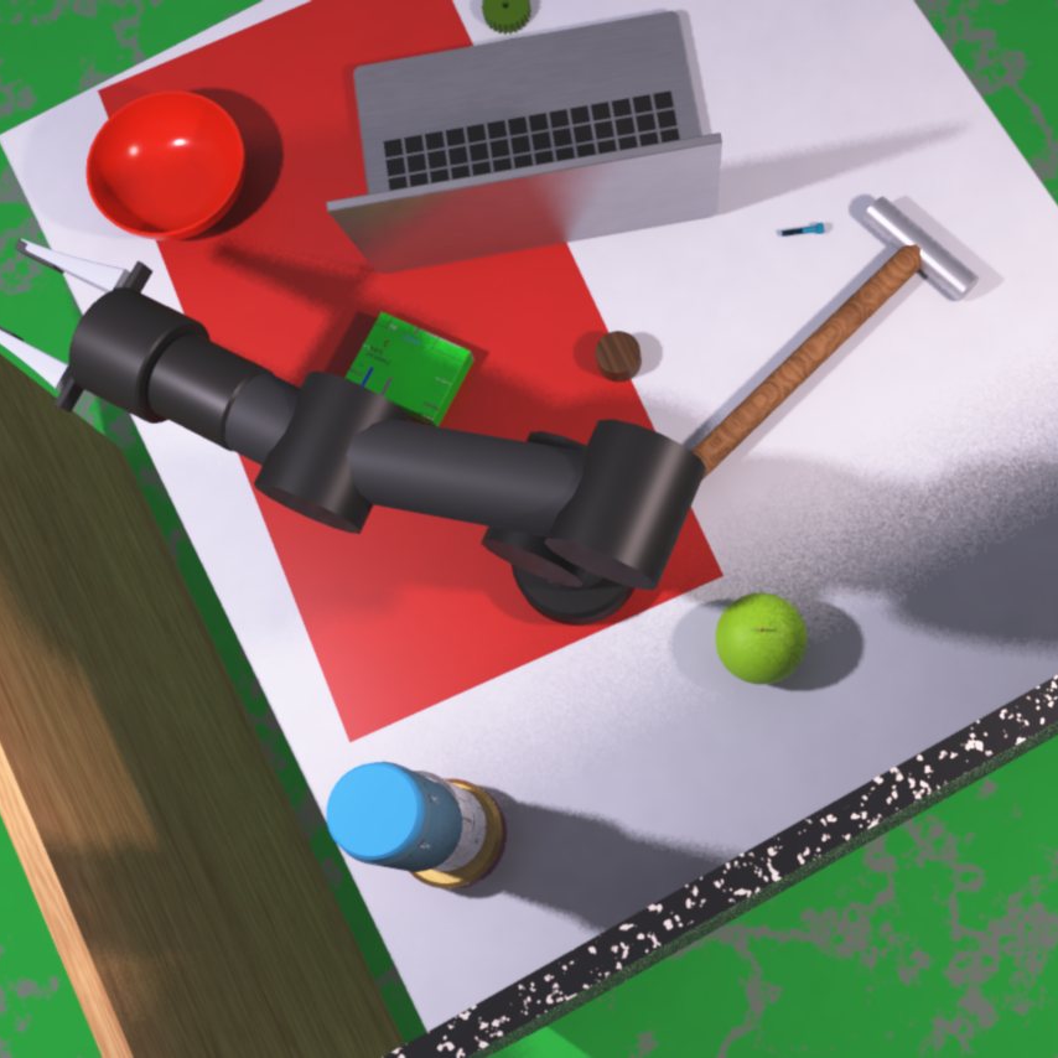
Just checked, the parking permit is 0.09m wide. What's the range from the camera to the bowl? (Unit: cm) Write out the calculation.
Actual size: about 13.7 cm
Edges: (87, 165), (244, 165)
Size in pixels = 244 - 87 = 157 px
Focal length: about 1510 px
Depth = focal length * actual size / size in pixels = 1510 * 13.7 / 157 = 131.8 cm
